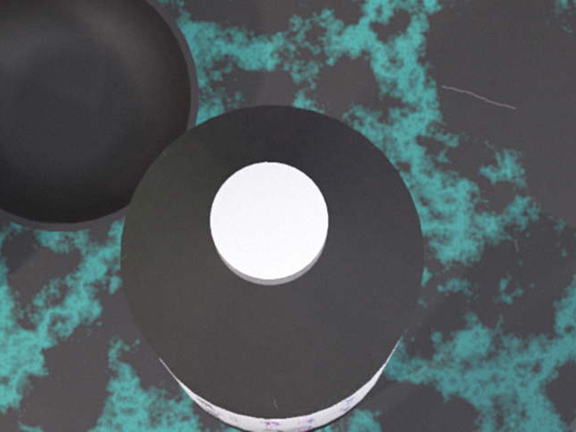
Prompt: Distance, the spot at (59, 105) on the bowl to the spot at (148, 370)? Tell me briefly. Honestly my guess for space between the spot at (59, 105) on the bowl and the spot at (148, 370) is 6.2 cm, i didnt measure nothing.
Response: Somewhere around 10.8 cm.

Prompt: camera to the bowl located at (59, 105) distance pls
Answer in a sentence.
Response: Its depth is about 92.5 cm.

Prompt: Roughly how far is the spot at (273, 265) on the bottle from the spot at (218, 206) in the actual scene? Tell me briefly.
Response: Roughly 2.1 cm.

